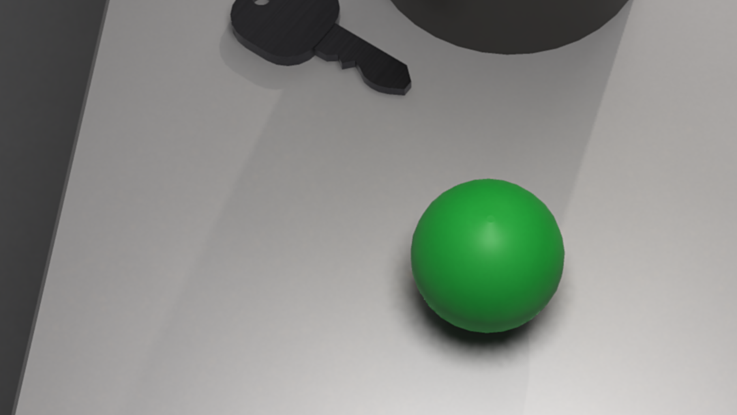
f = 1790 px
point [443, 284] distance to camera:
32 centimeters
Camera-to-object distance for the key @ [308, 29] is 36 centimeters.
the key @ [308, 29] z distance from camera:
36 centimeters
